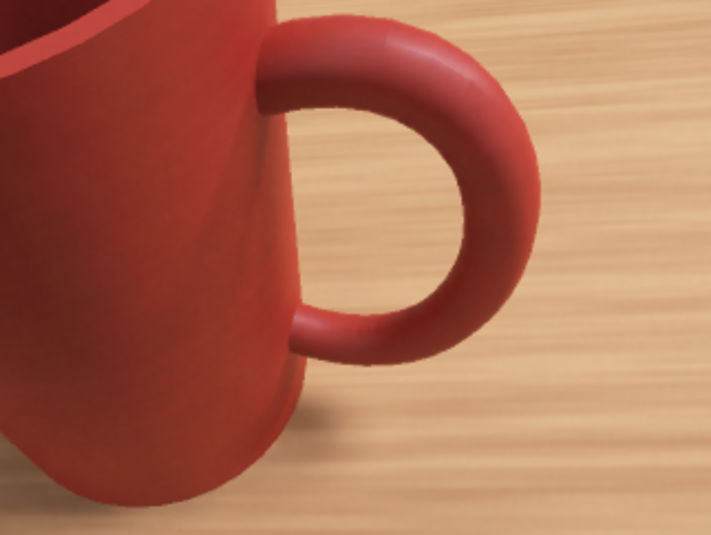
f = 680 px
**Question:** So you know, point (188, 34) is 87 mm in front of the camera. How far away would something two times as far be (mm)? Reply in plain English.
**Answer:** Going by the figure you gave, it's 174 mm.

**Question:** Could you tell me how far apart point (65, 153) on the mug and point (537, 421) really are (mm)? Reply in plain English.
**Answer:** I get 154 mm.

